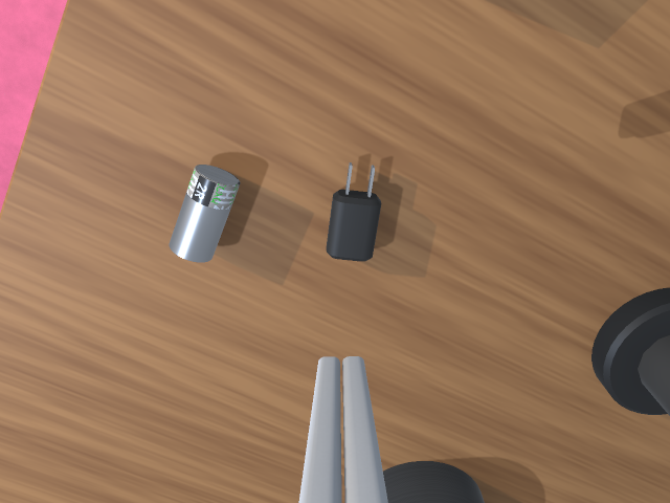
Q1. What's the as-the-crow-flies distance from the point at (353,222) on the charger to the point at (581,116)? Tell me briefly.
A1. My estimate is 14 cm.

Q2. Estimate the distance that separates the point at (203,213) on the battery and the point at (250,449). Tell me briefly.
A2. ~20 cm

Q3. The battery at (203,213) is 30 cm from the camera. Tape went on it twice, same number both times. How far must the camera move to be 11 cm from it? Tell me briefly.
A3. It works out to 19 cm.

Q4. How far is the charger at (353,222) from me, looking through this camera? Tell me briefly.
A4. The camera is 31 cm from the charger at (353,222).

